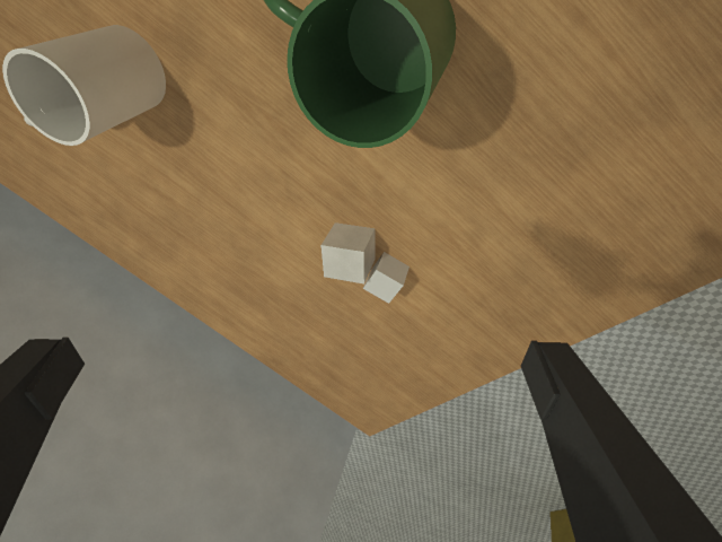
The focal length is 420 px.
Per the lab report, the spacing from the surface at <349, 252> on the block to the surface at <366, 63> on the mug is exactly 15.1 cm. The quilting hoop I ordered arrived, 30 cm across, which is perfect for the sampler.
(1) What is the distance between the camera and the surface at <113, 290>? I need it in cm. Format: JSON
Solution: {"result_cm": 60.1}
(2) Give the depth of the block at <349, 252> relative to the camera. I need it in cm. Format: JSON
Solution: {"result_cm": 37.5}
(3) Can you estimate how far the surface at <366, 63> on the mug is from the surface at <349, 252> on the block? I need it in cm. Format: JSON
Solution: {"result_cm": 15.1}
